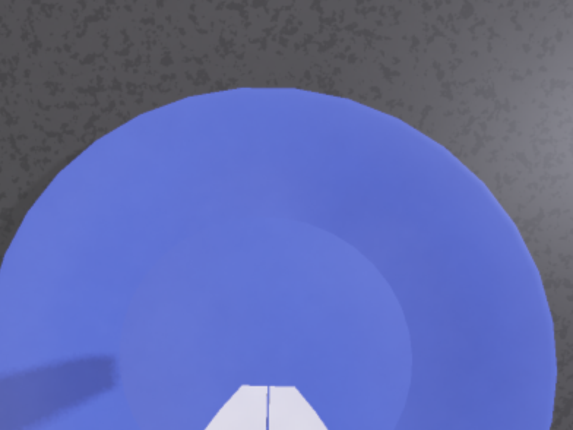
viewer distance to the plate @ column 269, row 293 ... 17 cm
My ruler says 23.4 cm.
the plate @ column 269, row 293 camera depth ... 23.4 cm
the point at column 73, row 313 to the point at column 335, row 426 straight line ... 19.5 cm
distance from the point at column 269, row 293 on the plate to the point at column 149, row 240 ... 8.8 cm
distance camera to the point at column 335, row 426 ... 23.7 cm
